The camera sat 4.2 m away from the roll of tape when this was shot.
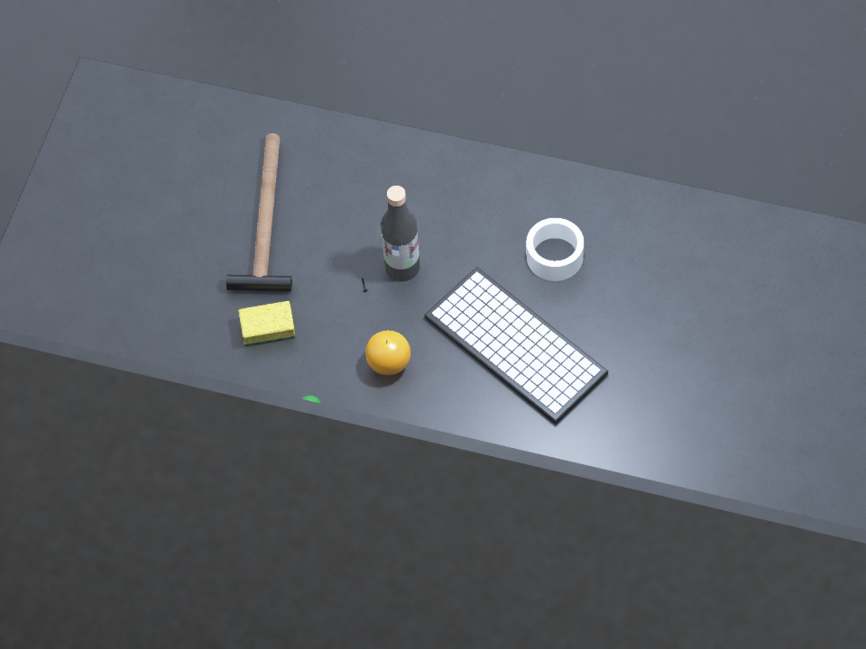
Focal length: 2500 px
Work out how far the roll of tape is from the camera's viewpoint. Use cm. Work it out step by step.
Depth ≈ 420.0 cm (from the question)
There's nothing to calculate: the depth is 420.0 cm.
